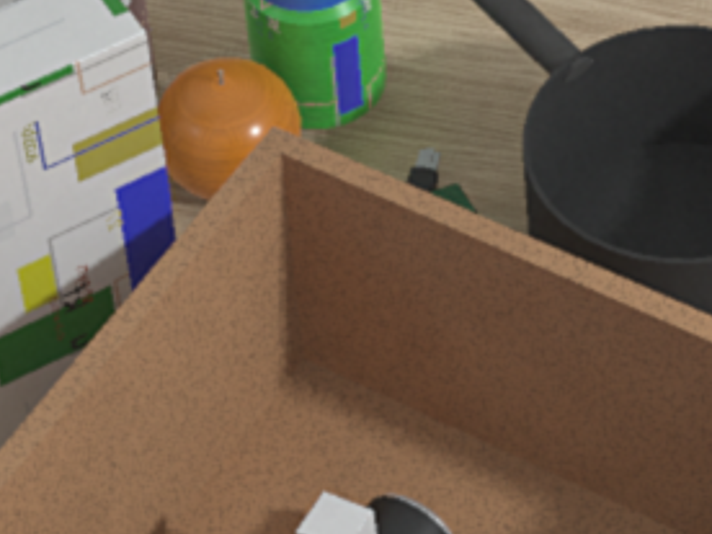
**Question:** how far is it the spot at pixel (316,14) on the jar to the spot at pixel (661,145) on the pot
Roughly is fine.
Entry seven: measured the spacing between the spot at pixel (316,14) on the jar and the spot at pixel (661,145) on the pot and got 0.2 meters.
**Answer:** 0.2 meters.

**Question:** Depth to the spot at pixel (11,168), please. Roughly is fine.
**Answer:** 1.6 meters.

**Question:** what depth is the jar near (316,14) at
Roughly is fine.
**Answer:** 1.8 meters.

